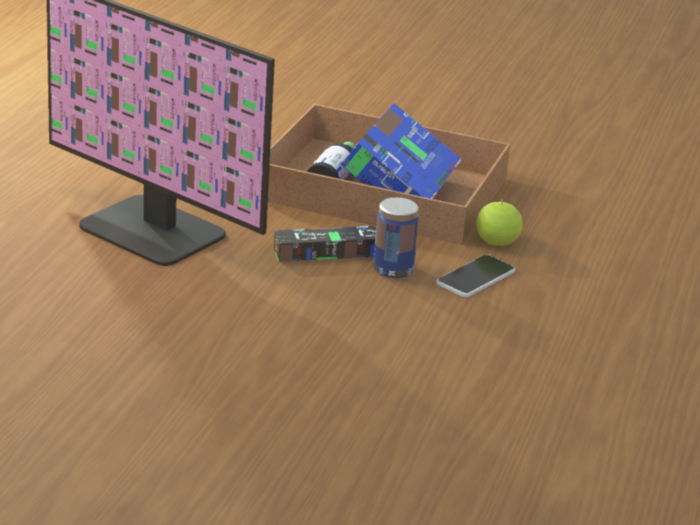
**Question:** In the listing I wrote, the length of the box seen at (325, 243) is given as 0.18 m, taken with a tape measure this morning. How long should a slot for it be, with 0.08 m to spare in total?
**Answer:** 0.26 m

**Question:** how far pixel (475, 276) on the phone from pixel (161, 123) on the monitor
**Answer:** approximately 0.61 m

